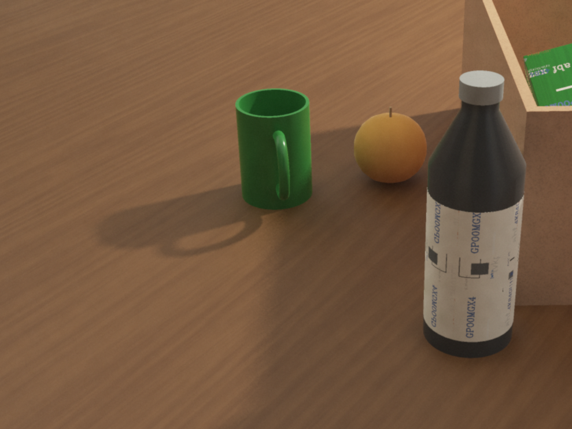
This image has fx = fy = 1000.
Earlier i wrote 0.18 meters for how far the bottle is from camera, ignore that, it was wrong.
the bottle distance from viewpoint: 0.695 meters
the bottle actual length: 0.215 meters
